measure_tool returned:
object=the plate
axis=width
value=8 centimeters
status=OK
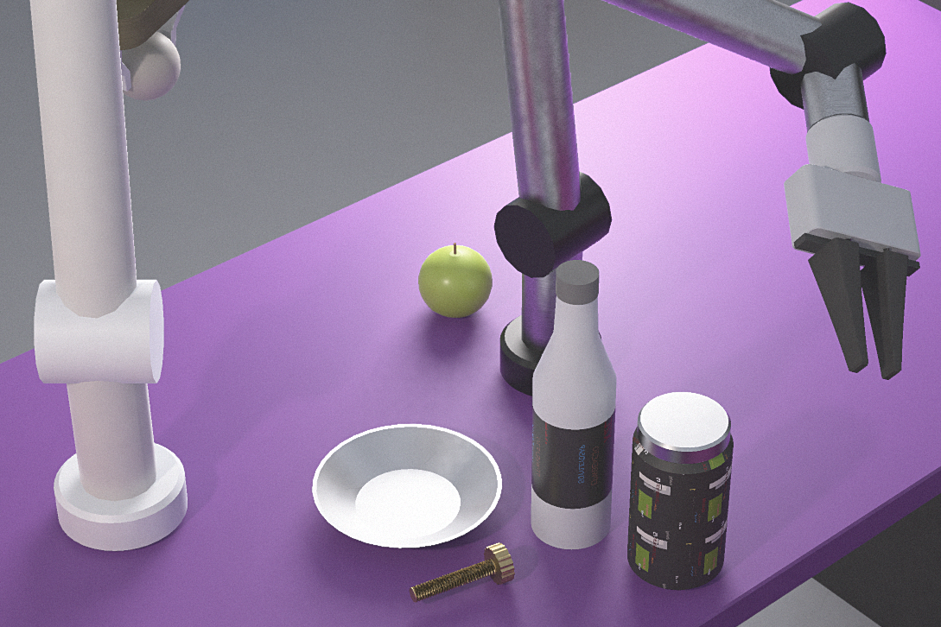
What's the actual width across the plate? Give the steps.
Physical size = 8.0 cm, as given
So the width is 8.0 cm.
